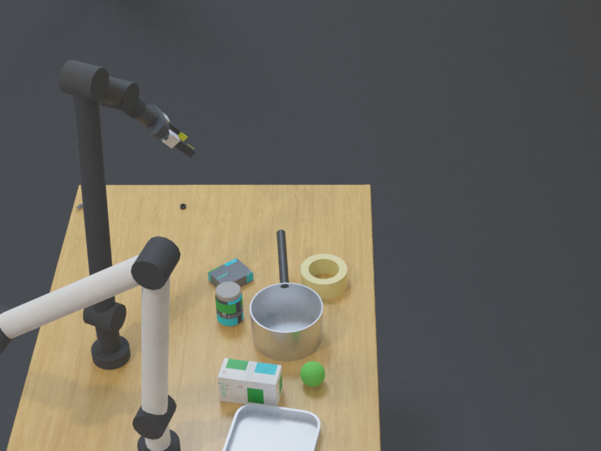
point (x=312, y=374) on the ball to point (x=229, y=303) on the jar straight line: 0.28 meters
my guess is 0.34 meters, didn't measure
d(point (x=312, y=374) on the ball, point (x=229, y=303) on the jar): 0.28 meters
